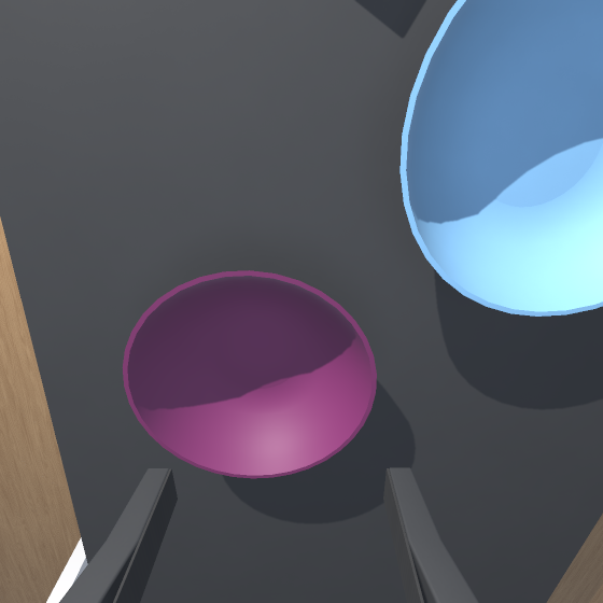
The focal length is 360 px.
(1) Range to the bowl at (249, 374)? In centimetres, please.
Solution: 28 cm
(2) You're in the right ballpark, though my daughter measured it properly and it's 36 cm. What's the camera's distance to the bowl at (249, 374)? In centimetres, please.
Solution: 36 cm
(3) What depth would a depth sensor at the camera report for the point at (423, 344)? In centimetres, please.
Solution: 35.5 cm
